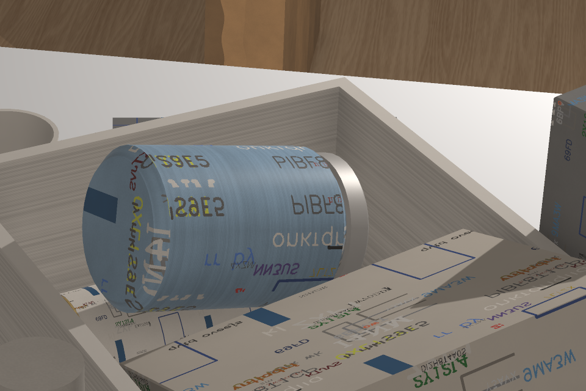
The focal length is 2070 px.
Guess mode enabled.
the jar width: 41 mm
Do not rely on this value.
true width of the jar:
85 mm.
